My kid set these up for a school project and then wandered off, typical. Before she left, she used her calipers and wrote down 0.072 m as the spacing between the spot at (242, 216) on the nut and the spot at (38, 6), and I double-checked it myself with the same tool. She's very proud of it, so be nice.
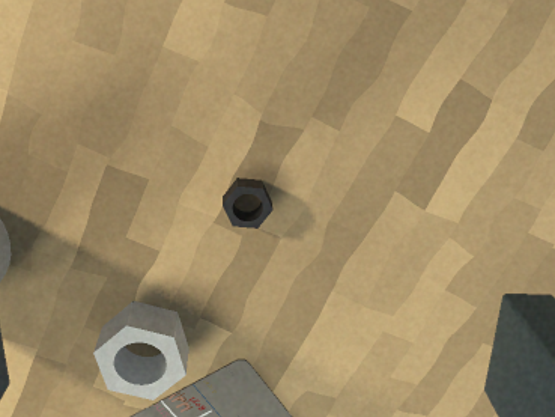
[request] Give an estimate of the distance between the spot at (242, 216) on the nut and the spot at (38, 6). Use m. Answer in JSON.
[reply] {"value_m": 0.072}
